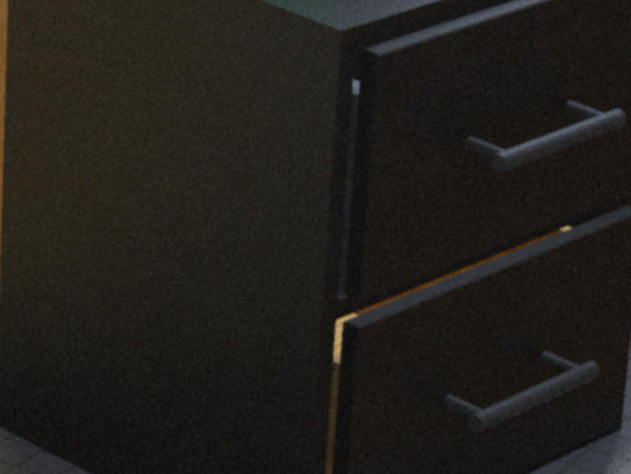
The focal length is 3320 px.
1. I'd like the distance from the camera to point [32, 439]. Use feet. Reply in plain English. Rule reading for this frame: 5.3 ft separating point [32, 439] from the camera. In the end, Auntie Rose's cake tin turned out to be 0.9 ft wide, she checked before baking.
The distance between the lens and point [32, 439] is 5.3 ft.
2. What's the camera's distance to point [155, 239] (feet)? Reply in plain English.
The distance between the lens and point [155, 239] is 5 ft.
